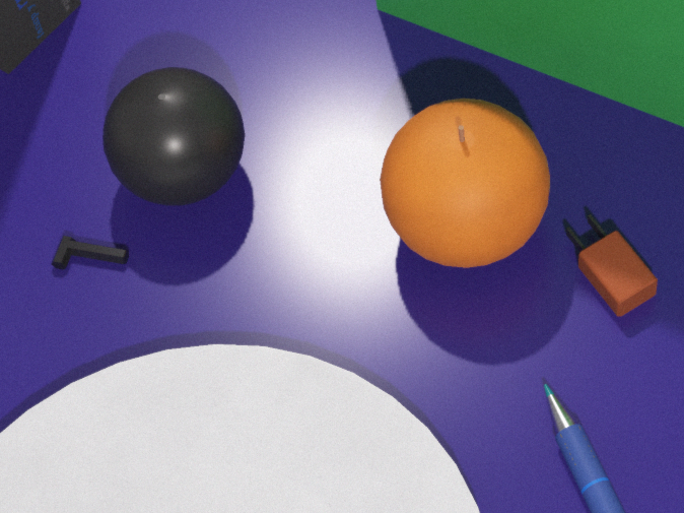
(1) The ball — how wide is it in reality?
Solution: Measured across, the ball comes to 6.5 centimetres.
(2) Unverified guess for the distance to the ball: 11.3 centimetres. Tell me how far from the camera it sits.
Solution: The z-distance from the camera to the ball is 83.2 centimetres.
